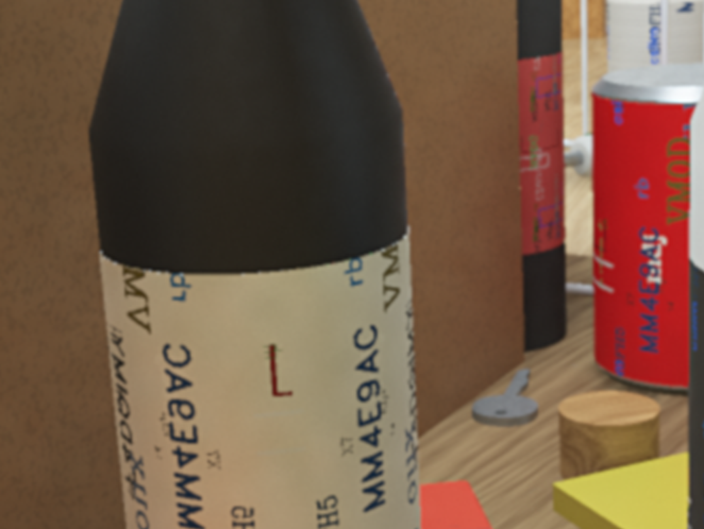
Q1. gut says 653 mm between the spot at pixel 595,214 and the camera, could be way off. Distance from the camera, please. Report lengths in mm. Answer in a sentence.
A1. It's 536 mm away.

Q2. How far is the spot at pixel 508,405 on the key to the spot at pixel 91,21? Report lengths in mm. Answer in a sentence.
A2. It comes to 235 mm.

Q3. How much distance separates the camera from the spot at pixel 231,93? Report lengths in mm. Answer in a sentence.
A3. Its depth is about 256 mm.

